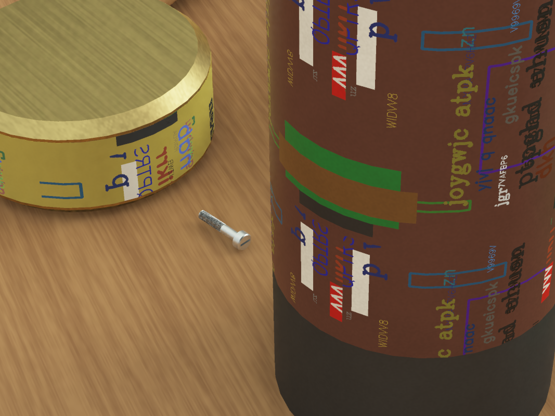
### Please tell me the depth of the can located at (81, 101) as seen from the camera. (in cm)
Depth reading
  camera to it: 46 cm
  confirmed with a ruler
46 cm

